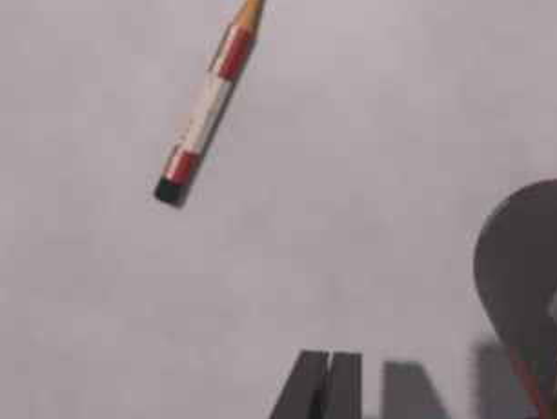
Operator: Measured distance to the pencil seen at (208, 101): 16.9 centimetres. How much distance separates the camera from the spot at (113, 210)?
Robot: 18.5 centimetres
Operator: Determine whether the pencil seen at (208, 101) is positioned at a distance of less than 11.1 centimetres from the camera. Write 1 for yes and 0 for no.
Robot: 0
